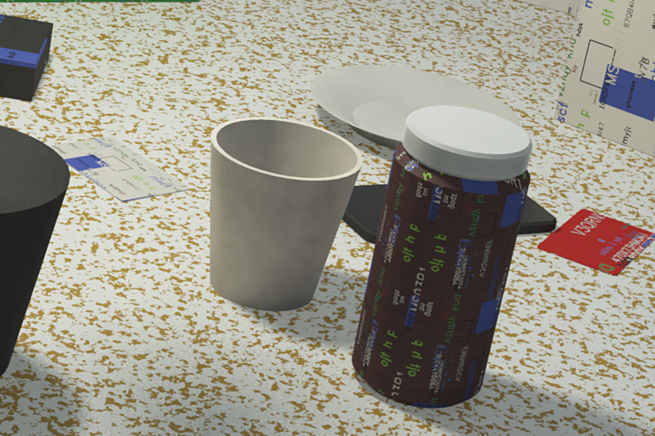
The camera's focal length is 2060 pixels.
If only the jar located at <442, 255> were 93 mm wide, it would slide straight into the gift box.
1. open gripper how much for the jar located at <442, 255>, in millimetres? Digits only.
70
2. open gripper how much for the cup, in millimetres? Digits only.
74
